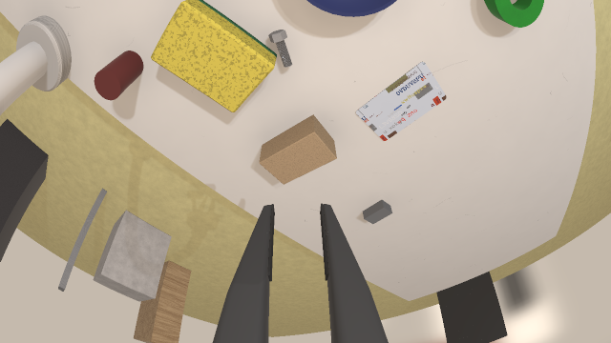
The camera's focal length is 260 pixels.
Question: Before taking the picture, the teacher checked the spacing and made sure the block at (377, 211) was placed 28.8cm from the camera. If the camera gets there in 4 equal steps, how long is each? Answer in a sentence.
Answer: That would be 7.2cm.

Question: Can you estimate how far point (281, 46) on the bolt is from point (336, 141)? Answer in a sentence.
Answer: Going straight from point (281, 46) on the bolt to point (336, 141) covers 10cm.

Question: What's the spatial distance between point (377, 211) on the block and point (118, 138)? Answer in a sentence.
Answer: Measured in 3D, the distance from point (377, 211) on the block to point (118, 138) is 105.5cm.

